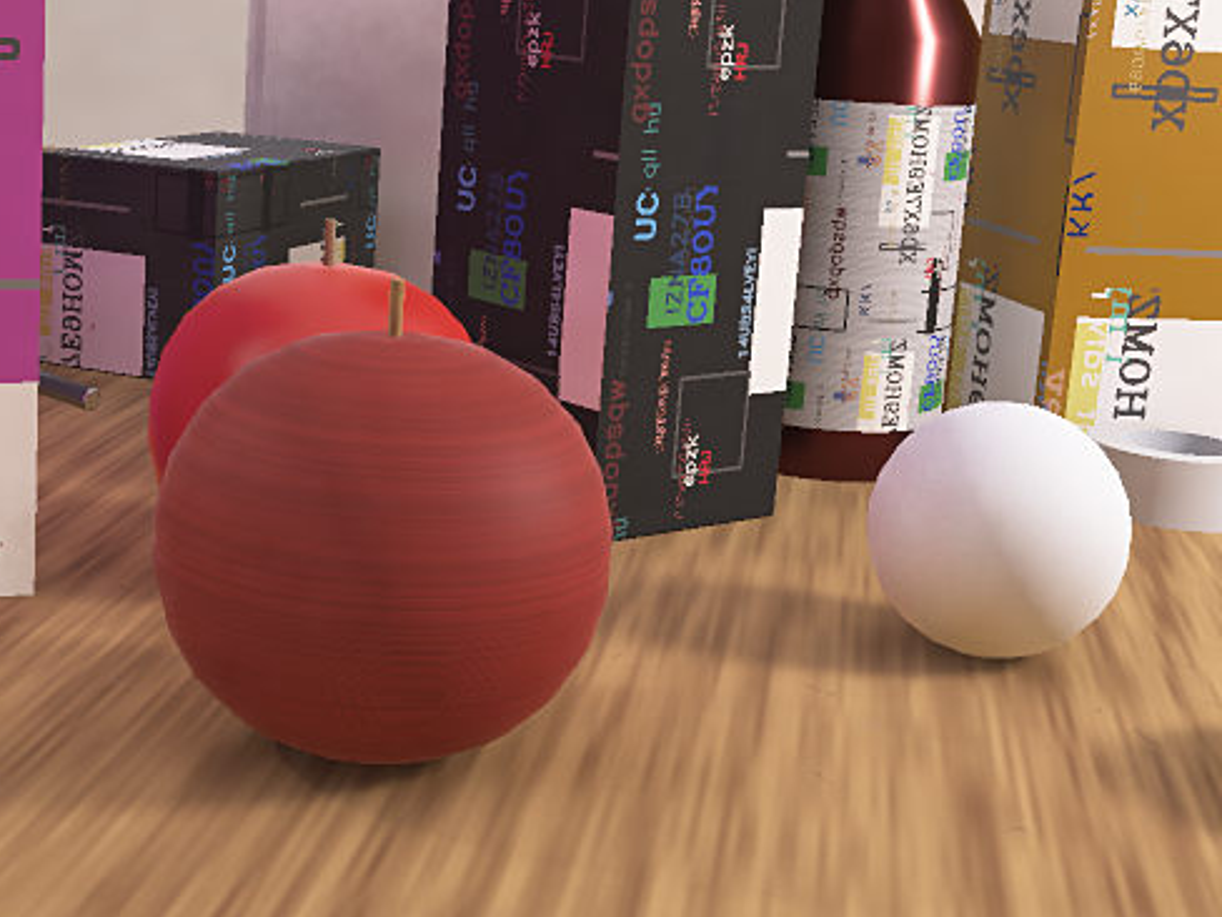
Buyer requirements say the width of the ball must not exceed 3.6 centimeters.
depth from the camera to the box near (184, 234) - 69.6 centimeters
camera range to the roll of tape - 59.6 centimeters
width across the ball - 5.4 centimeters
